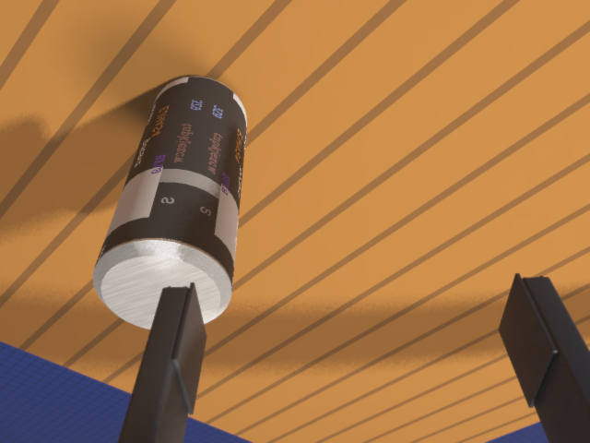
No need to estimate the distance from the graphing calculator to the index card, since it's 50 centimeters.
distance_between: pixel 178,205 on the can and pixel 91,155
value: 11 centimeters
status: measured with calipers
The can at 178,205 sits 15 centimeters from the camera.
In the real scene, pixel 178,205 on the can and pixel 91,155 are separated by 11 centimeters, point to point.
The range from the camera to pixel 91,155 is 24 centimeters.
